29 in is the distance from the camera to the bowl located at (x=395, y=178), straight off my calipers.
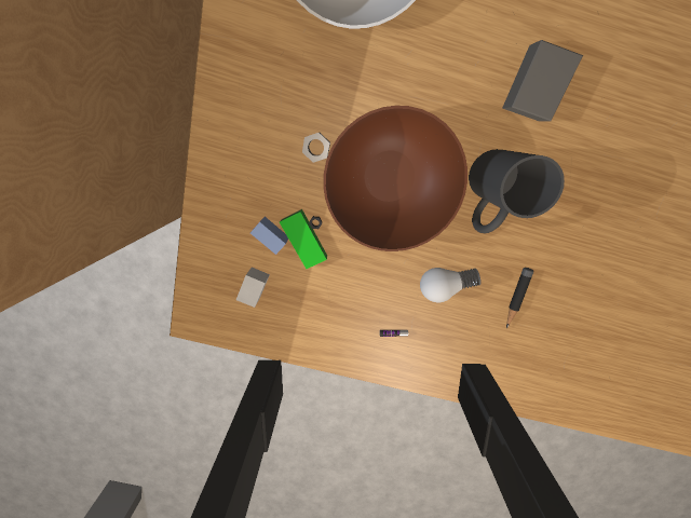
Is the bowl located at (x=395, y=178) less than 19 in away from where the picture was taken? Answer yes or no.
No

